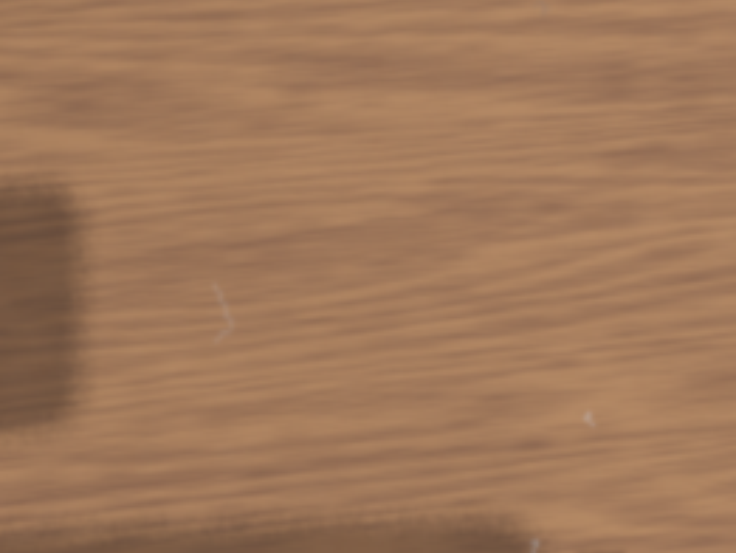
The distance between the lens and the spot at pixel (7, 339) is 140 mm.
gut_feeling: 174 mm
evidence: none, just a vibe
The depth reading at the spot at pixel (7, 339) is 140 mm.
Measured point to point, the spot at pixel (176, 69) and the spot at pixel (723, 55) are 87 mm apart.
